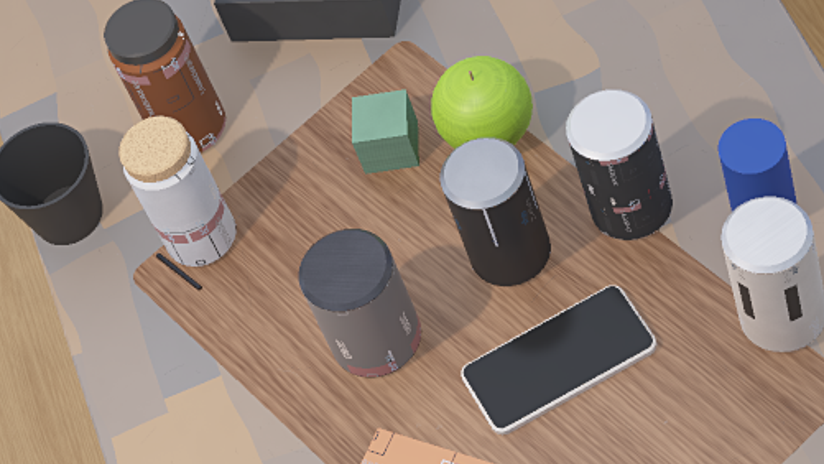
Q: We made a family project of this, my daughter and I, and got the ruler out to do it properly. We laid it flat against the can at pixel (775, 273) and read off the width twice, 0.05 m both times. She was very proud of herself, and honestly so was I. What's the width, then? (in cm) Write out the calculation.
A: True size ≈ 5.0 cm (as stated)
No estimate is needed, so the answer is 5.0 cm.
